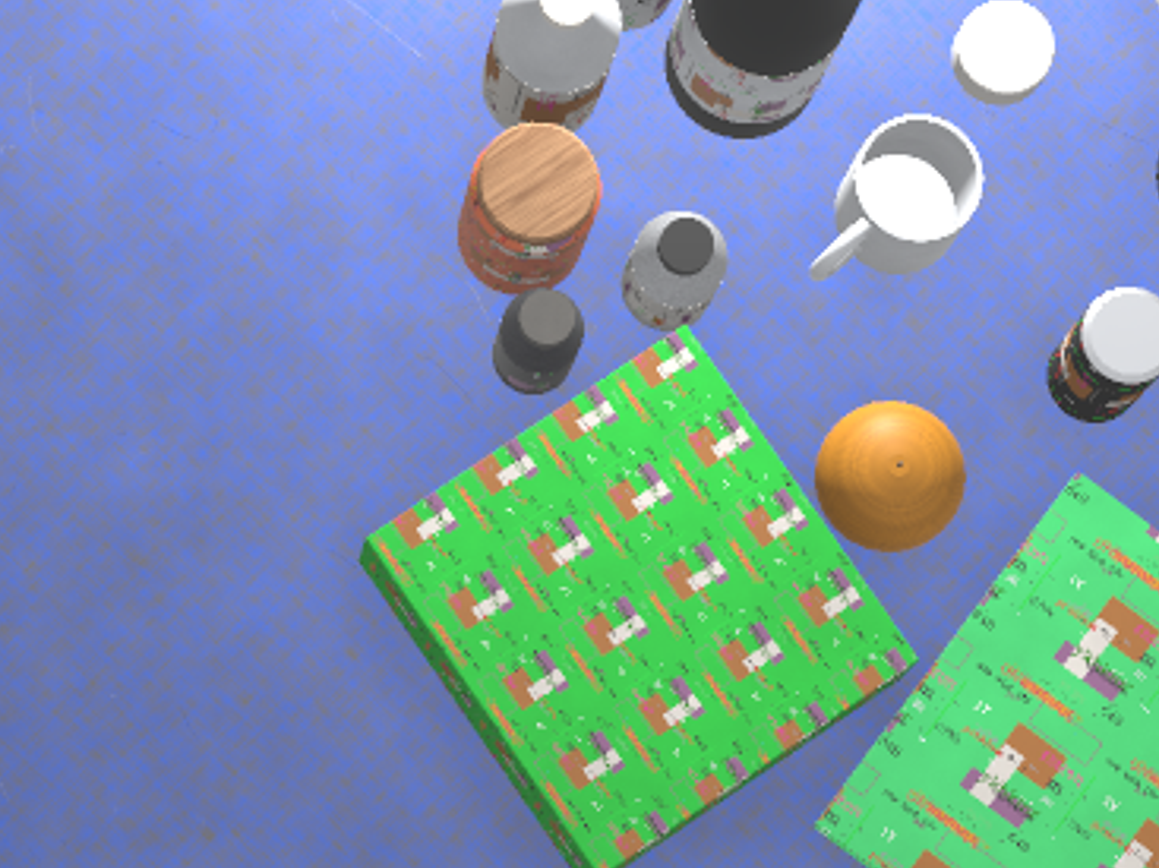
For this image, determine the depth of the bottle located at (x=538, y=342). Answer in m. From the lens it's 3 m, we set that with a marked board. 3
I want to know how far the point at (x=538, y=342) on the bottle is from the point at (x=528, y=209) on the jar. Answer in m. 0.07
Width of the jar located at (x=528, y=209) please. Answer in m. 0.06
